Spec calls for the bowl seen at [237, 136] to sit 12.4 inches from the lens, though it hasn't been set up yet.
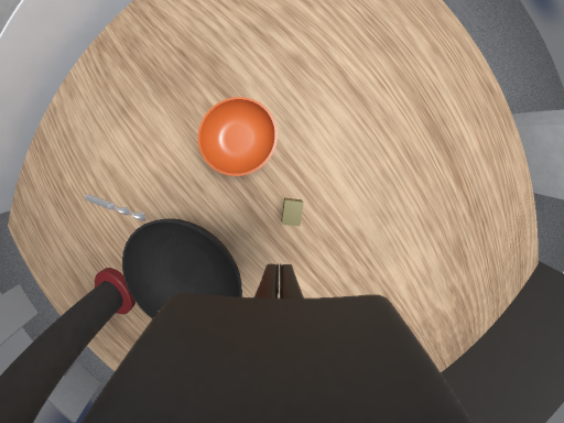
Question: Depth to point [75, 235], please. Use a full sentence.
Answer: The depth of point [75, 235] is 11.5 inches.

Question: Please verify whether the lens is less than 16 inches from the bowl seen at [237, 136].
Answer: Yes

